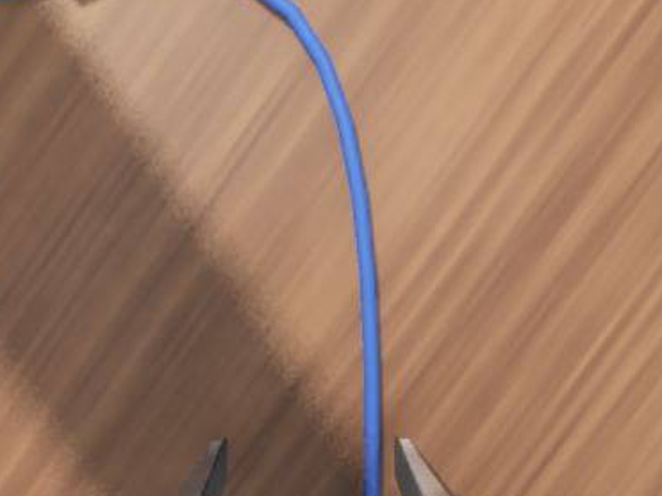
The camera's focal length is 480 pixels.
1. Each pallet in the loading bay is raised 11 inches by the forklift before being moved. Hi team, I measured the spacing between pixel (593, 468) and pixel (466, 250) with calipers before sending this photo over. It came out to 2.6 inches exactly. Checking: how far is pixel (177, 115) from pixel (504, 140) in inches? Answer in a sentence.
The Euclidean distance from pixel (177, 115) to pixel (504, 140) measures 3.2 inches.
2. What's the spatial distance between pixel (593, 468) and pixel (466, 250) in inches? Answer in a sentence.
The distance from pixel (593, 468) to pixel (466, 250) is 2.6 inches.
